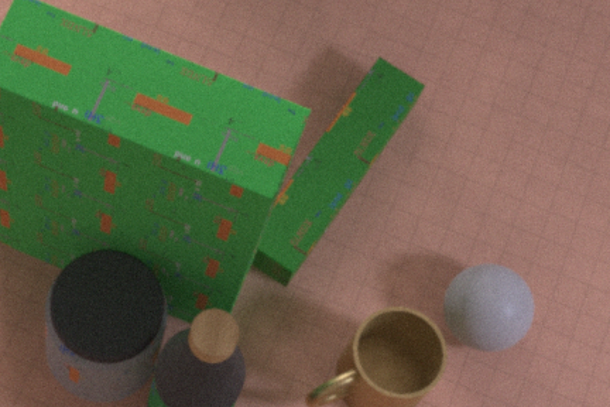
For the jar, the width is 3.3 in.
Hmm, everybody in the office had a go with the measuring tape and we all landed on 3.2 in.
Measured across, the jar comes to 3.2 in.
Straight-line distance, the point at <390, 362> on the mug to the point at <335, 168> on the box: 5.9 in.
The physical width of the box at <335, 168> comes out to 1.7 in.
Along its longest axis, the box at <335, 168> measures 7.6 in.
